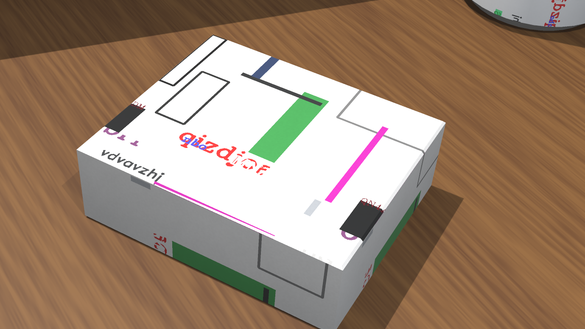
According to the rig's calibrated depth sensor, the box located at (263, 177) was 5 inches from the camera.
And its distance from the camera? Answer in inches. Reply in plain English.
That's 5 inches.
